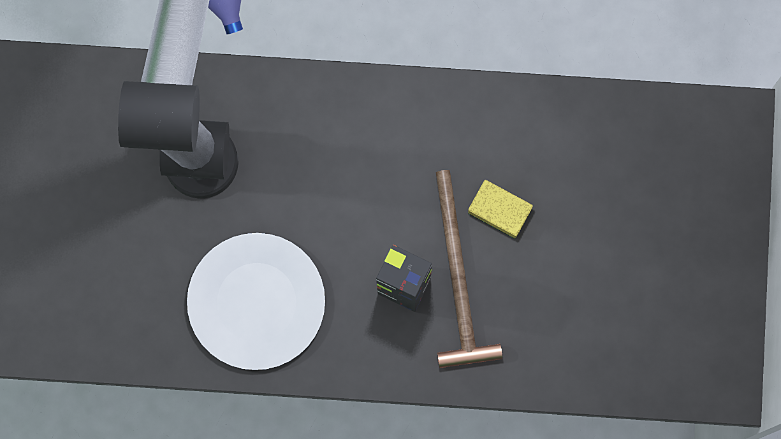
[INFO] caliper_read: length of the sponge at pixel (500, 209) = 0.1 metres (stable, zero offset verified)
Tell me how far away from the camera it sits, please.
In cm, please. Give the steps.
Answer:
Actual size ≈ 10.0 cm (from the question)
Edges: (475, 195), (524, 222)
Size in the image = √((524 − 475)² + (222 − 195)²) = 56 px
Focal length ≈ 2280 px
Depth = focal length × actual size / size in the image = 2280 × 10.0 / 56 = 407.1 cm
